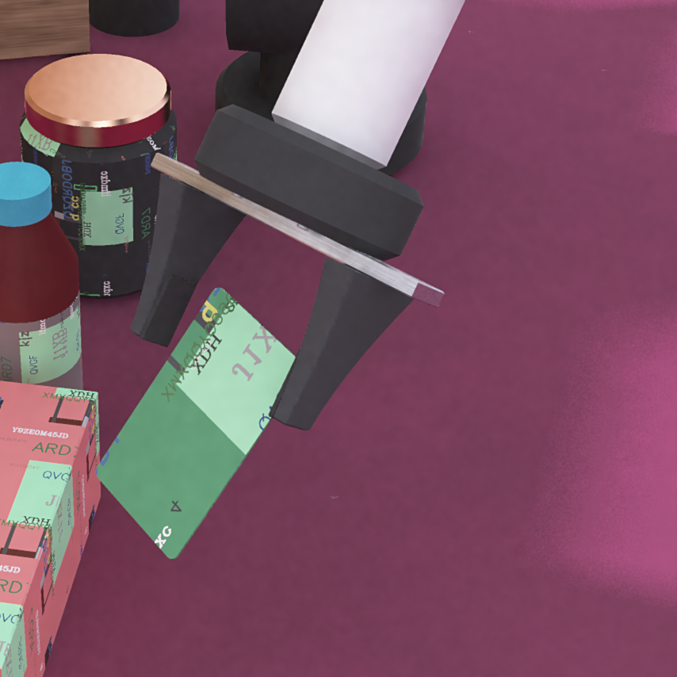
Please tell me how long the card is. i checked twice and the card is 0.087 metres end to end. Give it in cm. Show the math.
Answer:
True size ≈ 8.7 cm (given)
Answer: 8.7 cm
